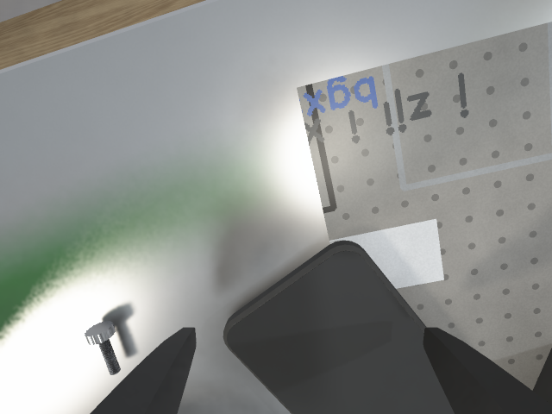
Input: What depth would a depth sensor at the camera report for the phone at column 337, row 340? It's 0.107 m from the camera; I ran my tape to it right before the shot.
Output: It's 0.107 m, as stated.
